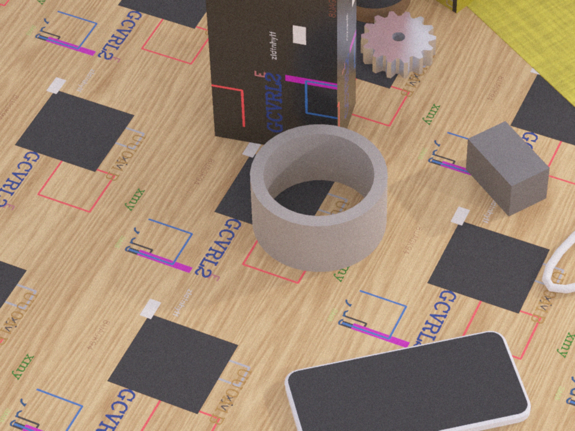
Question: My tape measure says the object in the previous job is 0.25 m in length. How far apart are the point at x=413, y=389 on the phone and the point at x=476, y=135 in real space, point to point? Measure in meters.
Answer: 0.21

